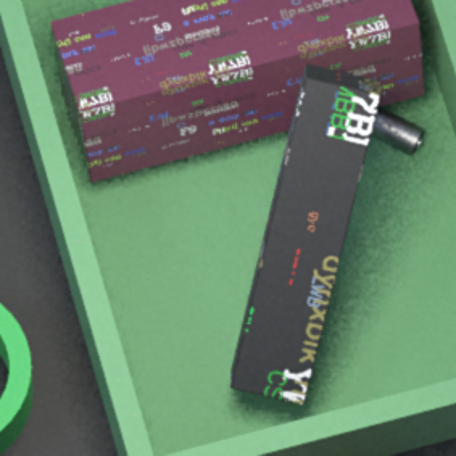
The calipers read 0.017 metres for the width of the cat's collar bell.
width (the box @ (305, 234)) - 0.05 metres
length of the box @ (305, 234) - 0.19 metres
